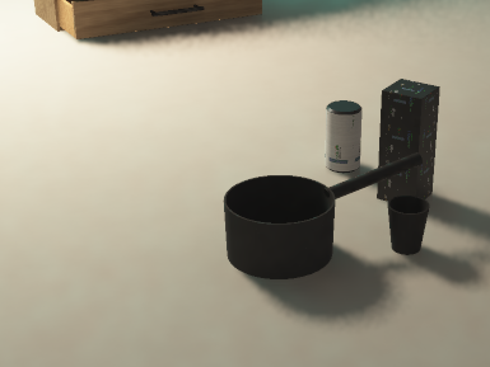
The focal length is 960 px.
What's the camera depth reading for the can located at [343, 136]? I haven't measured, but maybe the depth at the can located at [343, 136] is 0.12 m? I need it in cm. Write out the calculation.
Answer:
True span ≈ 13.1 cm
Endpoints: (342, 172), (344, 101)
Span in the image = √((344 - 342)² + (172 - 101)²) = 71 px
Depth = focal length · true span / span in the image = 960 · 13.1 / 71 = 177.1 cm
